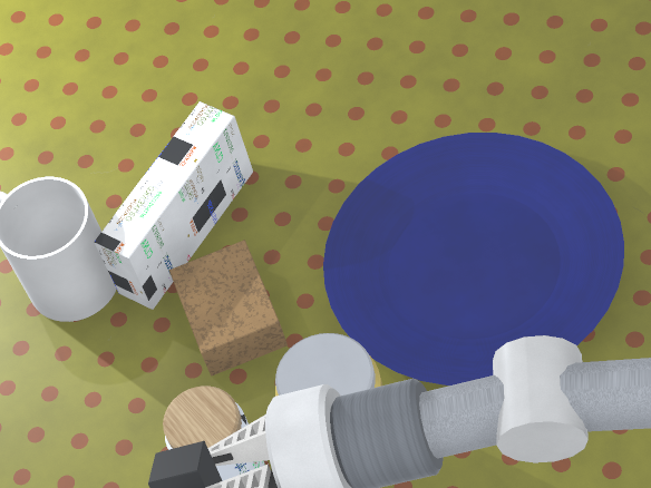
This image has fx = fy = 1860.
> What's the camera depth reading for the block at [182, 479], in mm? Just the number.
1175
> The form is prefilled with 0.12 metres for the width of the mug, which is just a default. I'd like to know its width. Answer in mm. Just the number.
84
